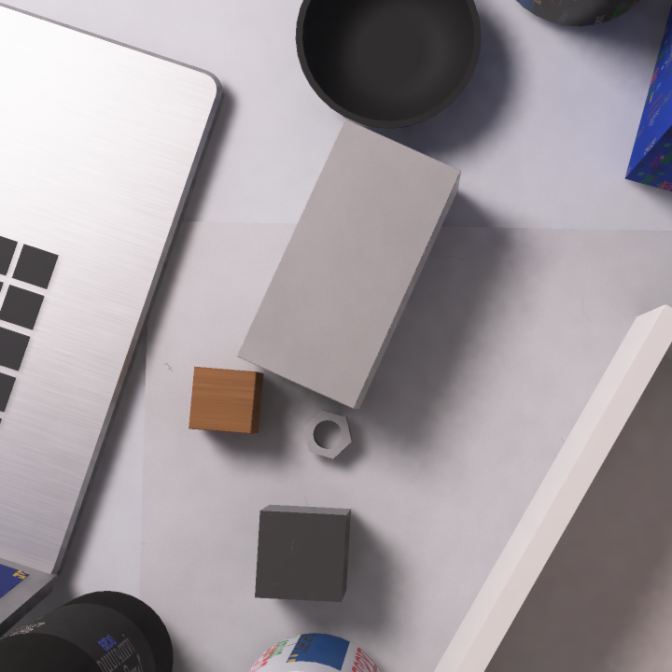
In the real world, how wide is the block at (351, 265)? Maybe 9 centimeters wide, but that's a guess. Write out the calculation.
Distance from the camera ≈ 57.2 cm
Edge pixels: (291, 237), (411, 292)
Apparent span = √((411 − 291)² + (292 − 237)²) = 132 px
Focal length ≈ 1370 px
Physical span = distance from the camera × apparent span ÷ focal length = 57.2 × 132 ÷ 1370 = 5.5 cm
